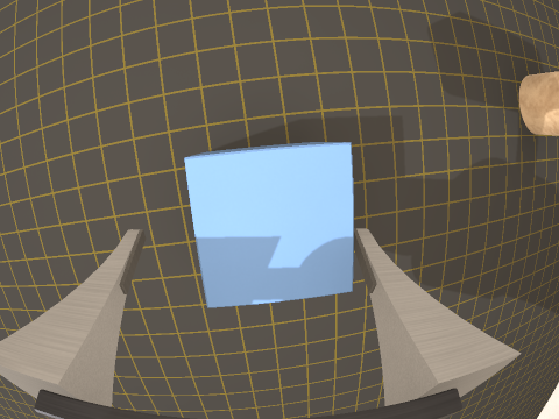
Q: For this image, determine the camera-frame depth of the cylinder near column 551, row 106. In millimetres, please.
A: 117
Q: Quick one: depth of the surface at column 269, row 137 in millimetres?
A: 132
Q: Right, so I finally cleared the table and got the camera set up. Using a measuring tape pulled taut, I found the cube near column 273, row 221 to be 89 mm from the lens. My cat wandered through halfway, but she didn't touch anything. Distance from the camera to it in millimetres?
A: 89
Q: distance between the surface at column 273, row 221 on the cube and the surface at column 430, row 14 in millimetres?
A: 147
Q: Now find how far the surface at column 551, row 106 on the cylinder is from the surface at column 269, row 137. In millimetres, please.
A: 172
